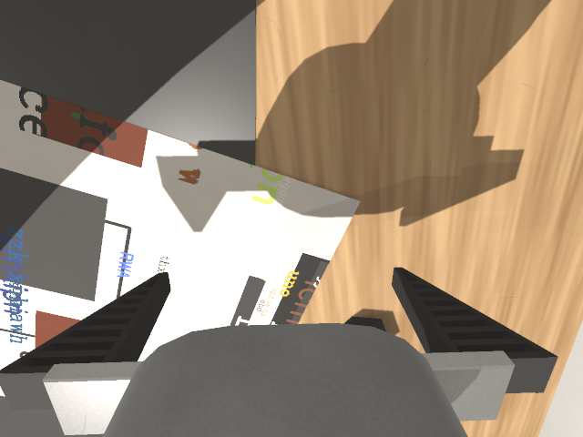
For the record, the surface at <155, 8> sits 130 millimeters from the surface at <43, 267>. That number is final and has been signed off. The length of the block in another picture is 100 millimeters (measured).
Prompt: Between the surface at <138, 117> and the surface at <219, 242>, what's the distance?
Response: About 64 millimeters.

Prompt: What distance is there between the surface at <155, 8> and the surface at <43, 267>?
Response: 130 millimeters.

